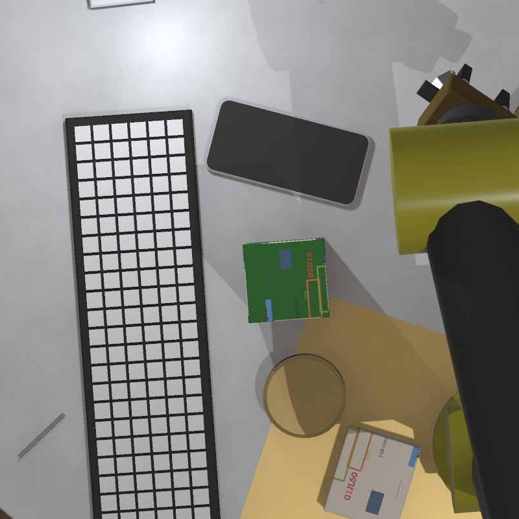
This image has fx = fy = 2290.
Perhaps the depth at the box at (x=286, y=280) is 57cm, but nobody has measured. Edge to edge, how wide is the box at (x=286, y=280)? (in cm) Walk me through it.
Distance from the camera ≈ 216.5 cm
Edge pixels: (245, 283), (326, 277)
Size in pixels = √((326 - 245)² + (283 - 277)²) = 81 px
Actual size = distance from the camera × size in pixels / focal length = 216.5 × 81 / 2290 = 7.7 cm
